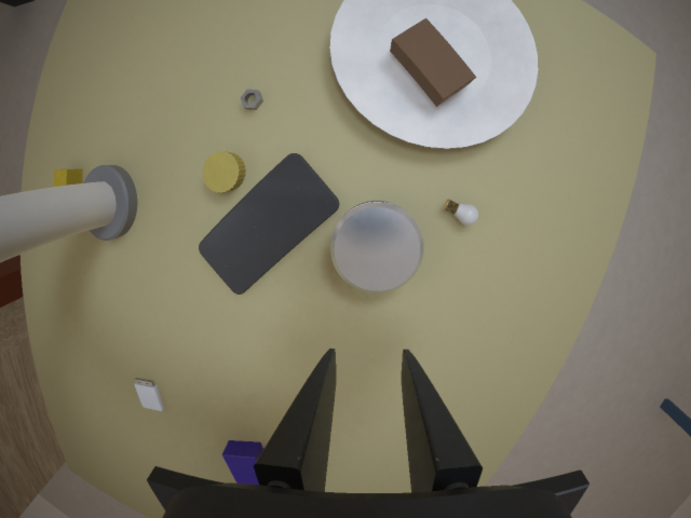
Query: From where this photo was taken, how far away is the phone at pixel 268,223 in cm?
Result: The depth is 32.6 cm.
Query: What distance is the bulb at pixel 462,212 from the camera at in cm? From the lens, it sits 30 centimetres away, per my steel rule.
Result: It's 30 cm away.
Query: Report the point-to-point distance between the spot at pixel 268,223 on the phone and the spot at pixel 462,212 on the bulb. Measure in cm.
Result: 18.9 cm
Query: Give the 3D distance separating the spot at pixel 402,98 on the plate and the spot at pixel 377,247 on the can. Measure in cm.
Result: 14.4 cm
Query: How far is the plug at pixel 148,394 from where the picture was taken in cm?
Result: The depth is 39.7 cm.
